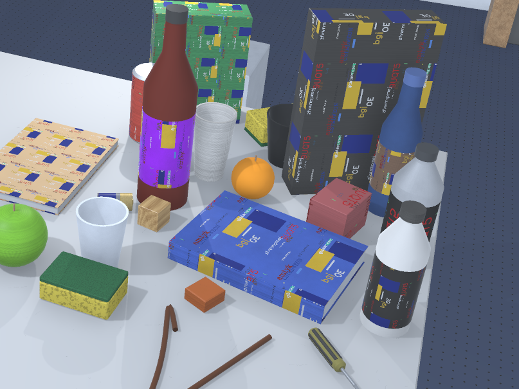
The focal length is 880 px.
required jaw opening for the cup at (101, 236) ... 60 mm
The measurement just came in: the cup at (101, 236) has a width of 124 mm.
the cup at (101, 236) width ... 124 mm
